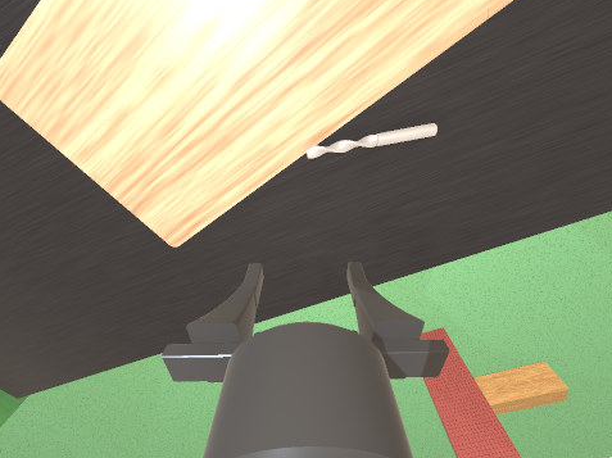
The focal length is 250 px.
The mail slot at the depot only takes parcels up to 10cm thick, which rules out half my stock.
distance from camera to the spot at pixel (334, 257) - 32cm
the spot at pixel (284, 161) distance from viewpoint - 26cm
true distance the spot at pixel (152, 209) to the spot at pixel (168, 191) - 3cm
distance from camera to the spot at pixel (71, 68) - 22cm
